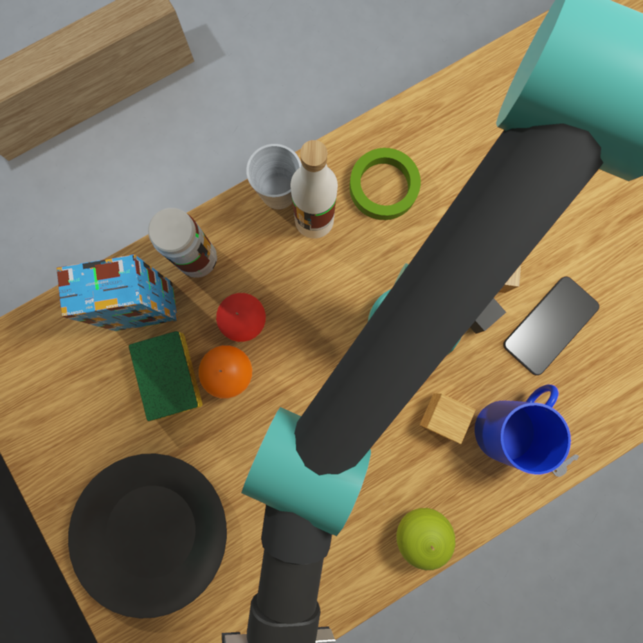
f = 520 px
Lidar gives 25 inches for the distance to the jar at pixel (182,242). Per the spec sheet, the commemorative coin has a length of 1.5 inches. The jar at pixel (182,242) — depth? Depth: 25 inches.
